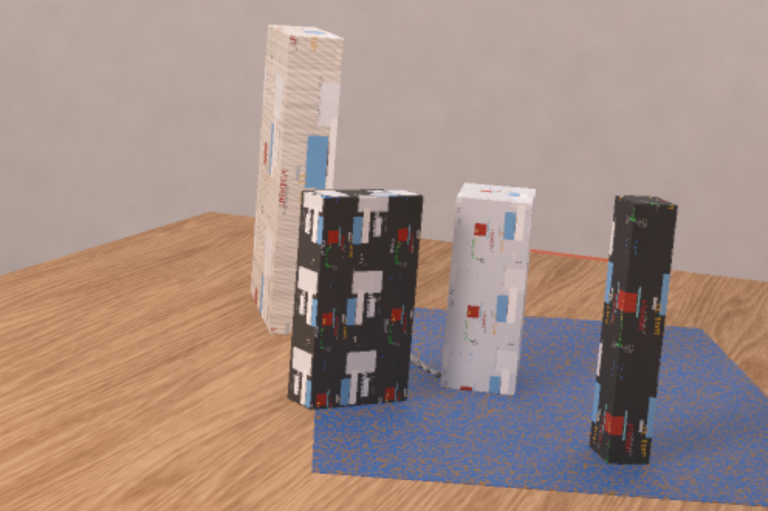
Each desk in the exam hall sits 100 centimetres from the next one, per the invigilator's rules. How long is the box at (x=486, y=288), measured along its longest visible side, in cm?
18
